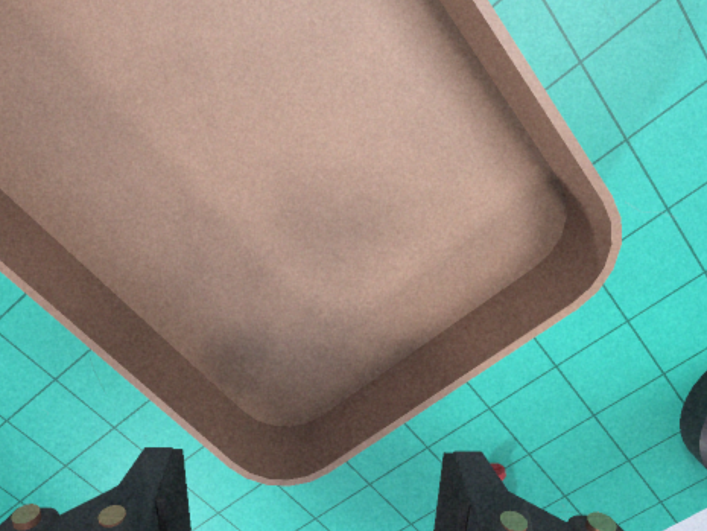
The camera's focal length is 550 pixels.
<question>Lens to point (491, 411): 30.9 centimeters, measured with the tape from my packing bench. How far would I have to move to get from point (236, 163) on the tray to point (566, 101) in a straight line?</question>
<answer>14.6 centimeters</answer>
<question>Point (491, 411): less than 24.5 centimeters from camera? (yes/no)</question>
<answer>no</answer>
